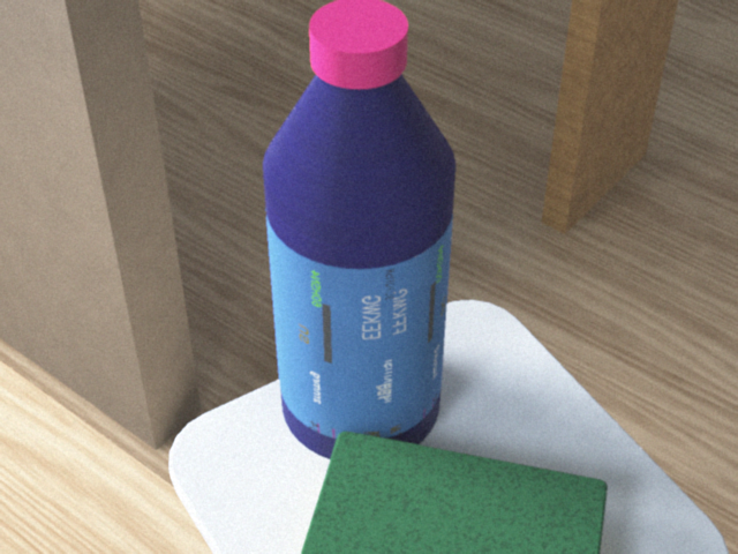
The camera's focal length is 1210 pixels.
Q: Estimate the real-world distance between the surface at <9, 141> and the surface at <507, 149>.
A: 1046 mm
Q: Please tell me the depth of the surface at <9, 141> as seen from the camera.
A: 1497 mm
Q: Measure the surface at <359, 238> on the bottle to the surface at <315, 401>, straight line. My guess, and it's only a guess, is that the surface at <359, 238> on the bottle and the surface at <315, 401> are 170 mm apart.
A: 89 mm
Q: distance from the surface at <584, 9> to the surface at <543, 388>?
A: 1393 mm
